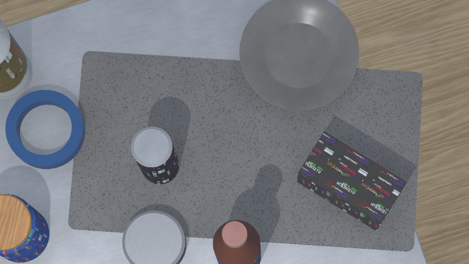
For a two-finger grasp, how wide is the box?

0.08 metres

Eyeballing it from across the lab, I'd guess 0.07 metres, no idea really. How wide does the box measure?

0.08 metres

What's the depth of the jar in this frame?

1.59 metres

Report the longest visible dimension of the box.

0.13 metres

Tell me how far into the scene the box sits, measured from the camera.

1.65 metres

